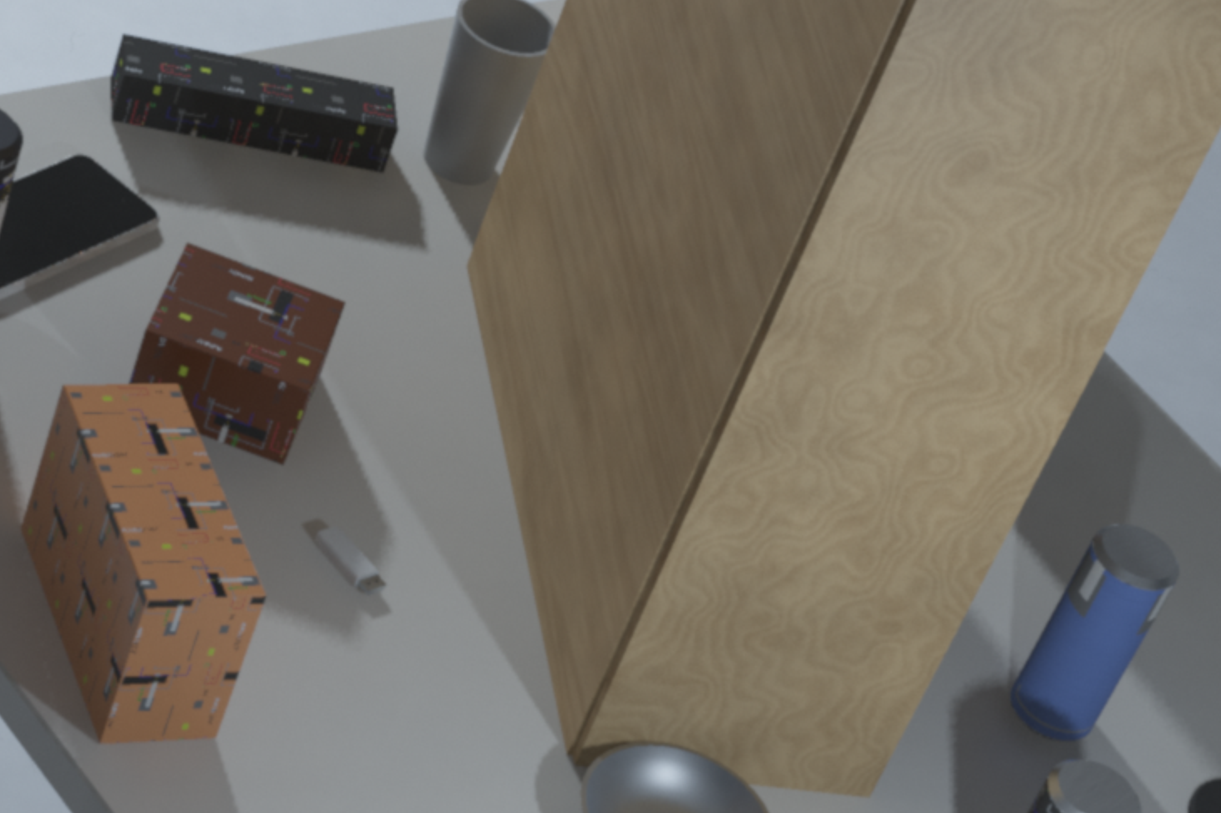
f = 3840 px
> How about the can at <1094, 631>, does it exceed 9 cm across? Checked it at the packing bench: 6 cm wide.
No
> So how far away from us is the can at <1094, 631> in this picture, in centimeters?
255 cm
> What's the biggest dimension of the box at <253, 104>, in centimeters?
21 cm
